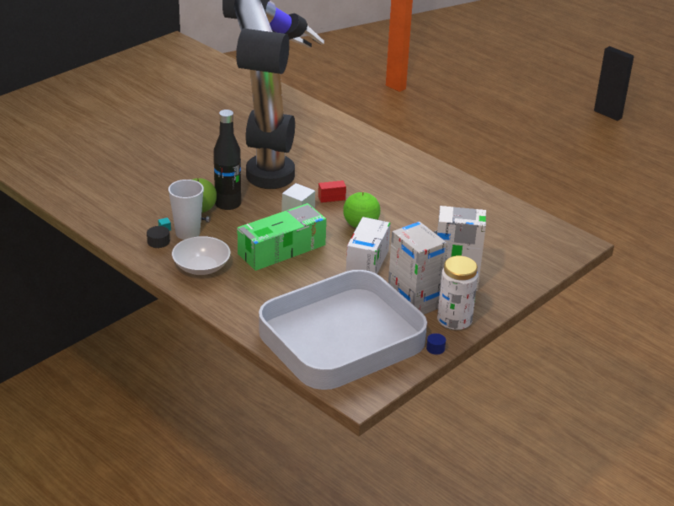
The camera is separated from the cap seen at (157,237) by 8.5 ft.
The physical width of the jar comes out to 0.2 ft.
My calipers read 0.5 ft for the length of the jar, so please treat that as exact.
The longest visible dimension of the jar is 0.5 ft.
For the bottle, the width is 0.2 ft.
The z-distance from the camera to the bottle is 9 ft.
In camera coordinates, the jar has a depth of 7.9 ft.
